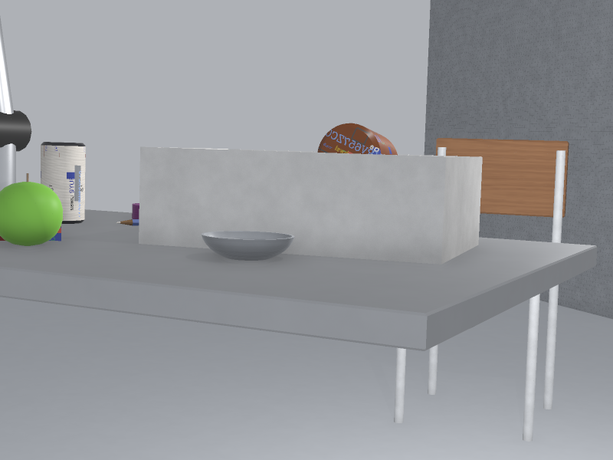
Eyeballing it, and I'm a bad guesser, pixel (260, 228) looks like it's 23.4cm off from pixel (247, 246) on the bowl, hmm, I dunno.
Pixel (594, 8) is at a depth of 497.7cm.
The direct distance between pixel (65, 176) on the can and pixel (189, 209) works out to 35.3cm.
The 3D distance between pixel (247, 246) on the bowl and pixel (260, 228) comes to 11.7cm.
